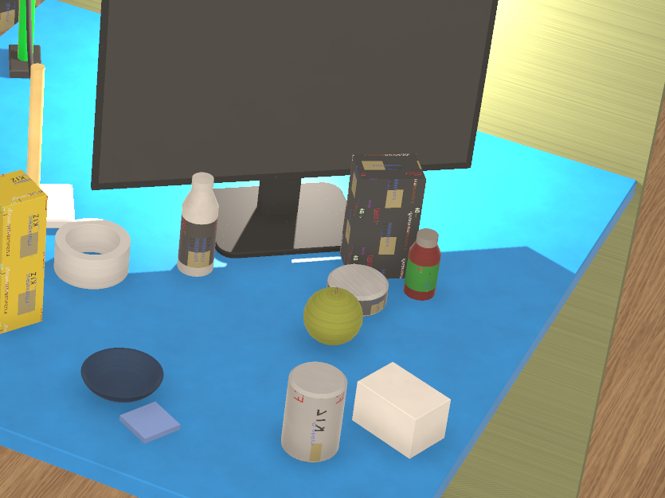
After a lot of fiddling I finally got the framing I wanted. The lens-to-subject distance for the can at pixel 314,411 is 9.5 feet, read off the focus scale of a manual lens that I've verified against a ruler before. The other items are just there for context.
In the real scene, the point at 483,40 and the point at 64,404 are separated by 2.6 feet, point to point.
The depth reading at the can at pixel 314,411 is 9.5 feet.
